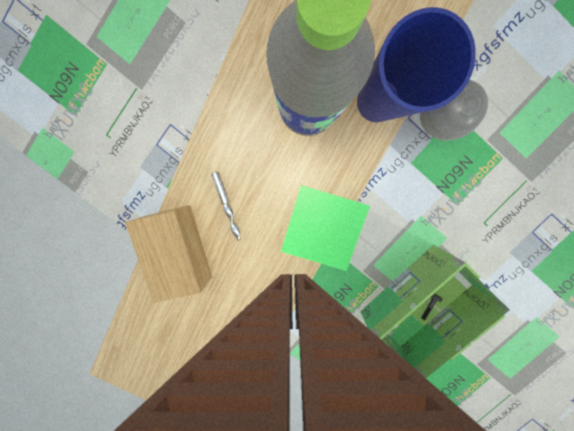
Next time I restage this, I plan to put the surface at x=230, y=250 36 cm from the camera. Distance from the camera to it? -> 31 cm
